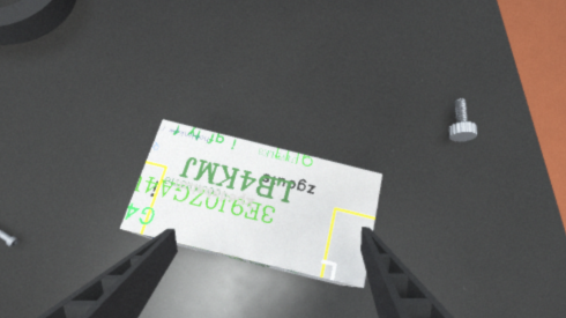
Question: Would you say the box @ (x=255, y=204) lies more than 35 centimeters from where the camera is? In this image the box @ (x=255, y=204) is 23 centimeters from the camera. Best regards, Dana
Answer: Nope.

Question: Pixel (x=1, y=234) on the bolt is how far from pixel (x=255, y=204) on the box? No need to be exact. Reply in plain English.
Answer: I get 20 centimeters.

